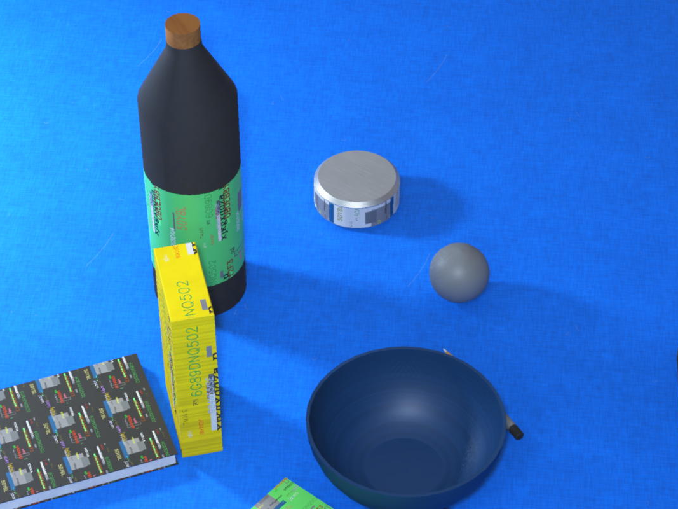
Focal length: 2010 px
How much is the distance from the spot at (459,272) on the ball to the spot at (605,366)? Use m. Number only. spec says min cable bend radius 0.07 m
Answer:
0.16
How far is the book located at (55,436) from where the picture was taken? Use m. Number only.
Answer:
1.76
